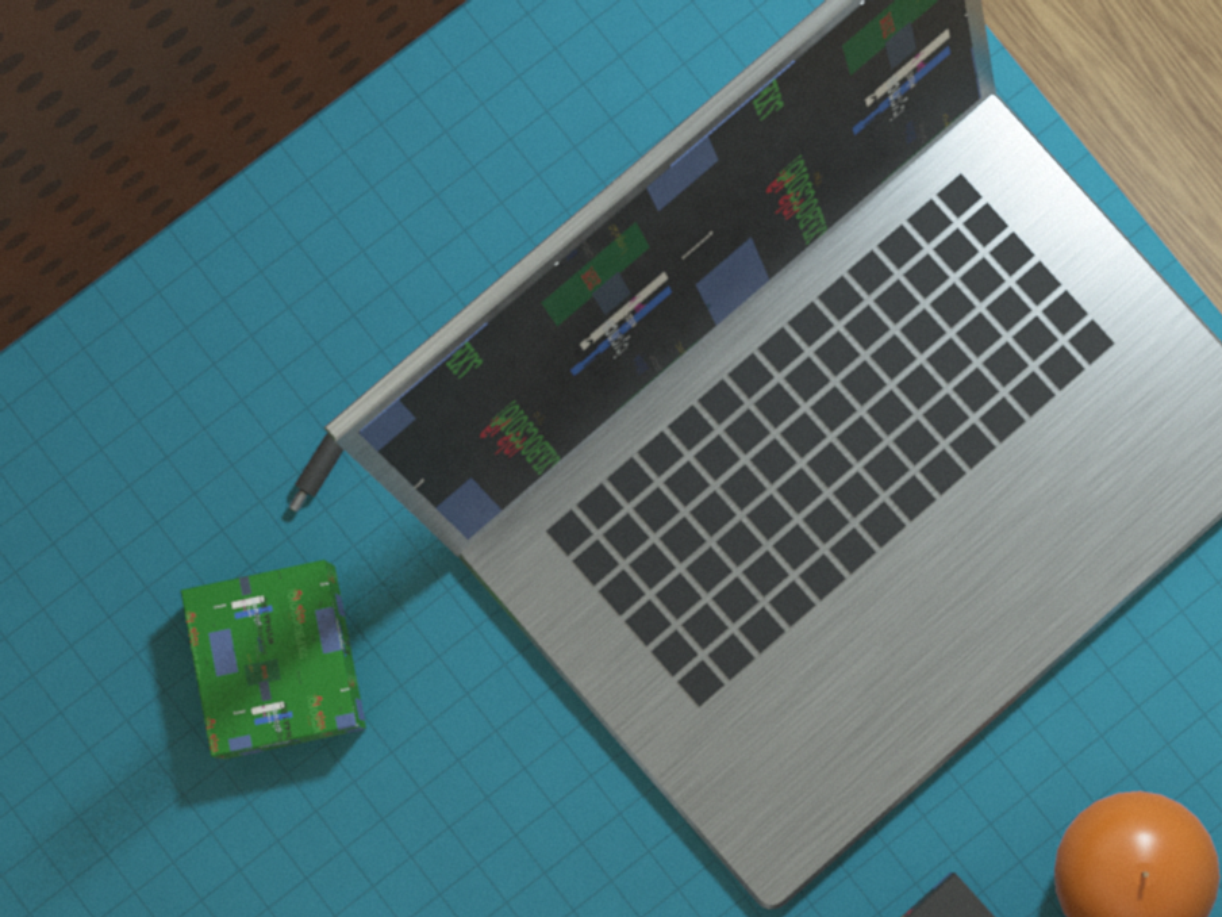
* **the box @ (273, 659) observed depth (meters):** 1.36
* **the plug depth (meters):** 1.39
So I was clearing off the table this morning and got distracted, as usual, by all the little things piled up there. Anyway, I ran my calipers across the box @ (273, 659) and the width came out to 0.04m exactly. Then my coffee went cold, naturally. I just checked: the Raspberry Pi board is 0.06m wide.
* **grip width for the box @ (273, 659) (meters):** 0.04
